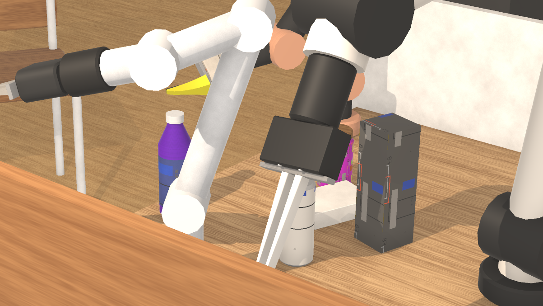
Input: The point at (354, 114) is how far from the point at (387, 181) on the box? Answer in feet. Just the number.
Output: 1.7
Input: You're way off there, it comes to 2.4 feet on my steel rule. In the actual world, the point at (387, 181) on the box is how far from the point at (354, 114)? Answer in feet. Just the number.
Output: 2.4
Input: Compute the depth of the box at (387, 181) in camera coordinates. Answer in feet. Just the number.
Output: 8
